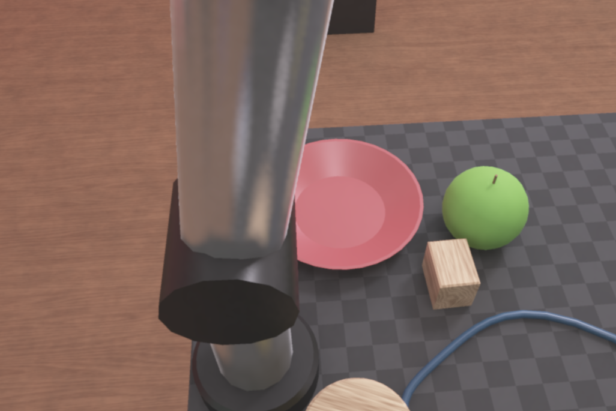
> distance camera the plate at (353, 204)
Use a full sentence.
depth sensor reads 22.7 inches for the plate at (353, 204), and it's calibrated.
The range from the camera to the plate at (353, 204) is 22.7 inches.
